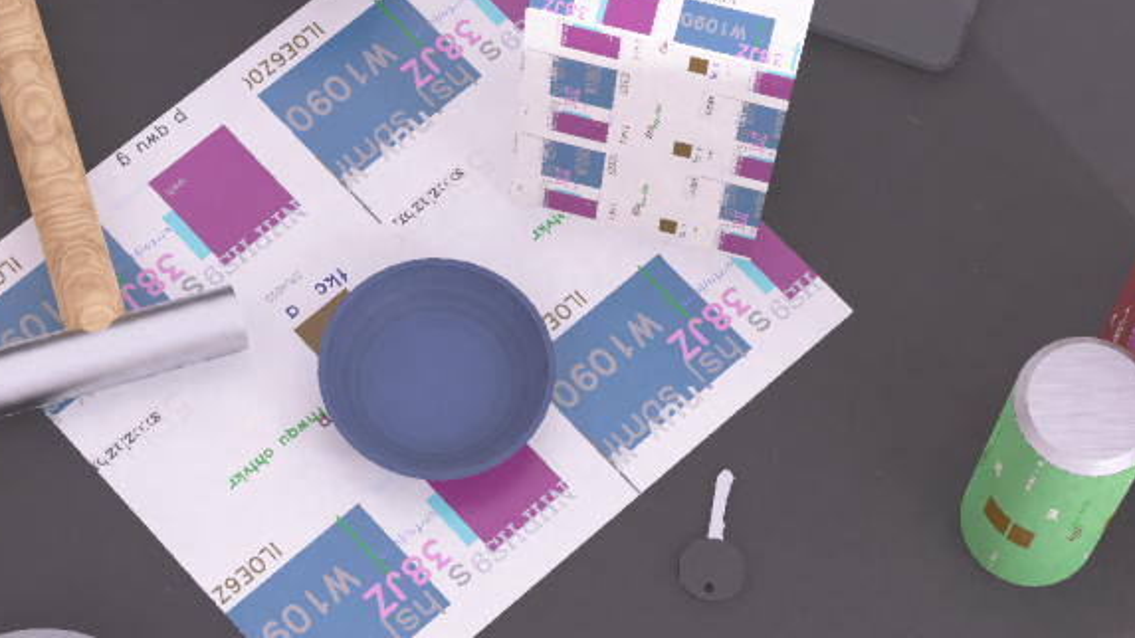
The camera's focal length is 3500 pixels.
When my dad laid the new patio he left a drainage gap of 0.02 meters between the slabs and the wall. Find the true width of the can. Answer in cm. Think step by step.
Depth ~ 126.0 cm
Opposite edges: (996, 430), (1123, 494)
Size in pixels = sqrt((1123 - 996)**2 + (494 - 430)**2) = 142 px
Actual size = depth * size in pixels / focal length = 126.0 * 142 / 3500 = 5.1 cm
